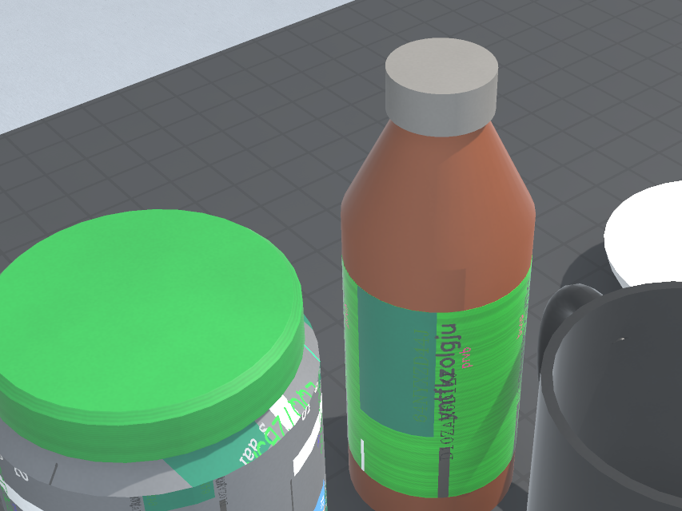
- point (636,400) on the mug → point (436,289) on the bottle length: 7.3 cm.
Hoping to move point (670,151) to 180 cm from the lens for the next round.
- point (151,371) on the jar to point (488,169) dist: 12 cm.
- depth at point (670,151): 57.8 cm.
